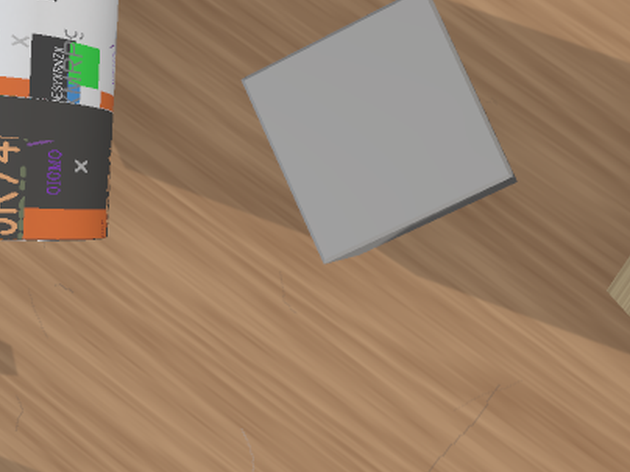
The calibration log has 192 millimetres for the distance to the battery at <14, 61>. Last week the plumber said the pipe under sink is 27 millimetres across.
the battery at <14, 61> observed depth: 192 millimetres
